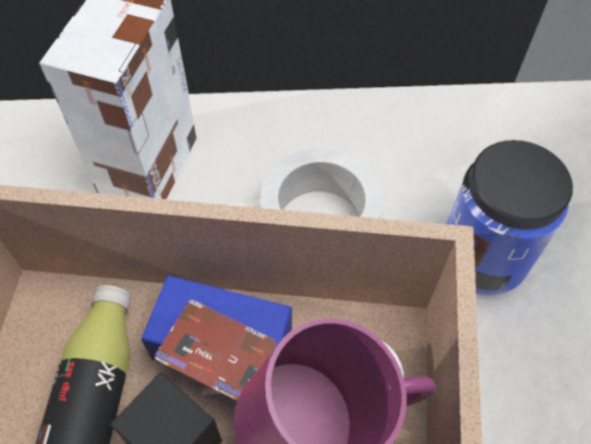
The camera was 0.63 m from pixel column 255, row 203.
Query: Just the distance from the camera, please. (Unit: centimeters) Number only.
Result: 63
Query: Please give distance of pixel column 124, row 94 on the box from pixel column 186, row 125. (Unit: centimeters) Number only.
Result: 14.3
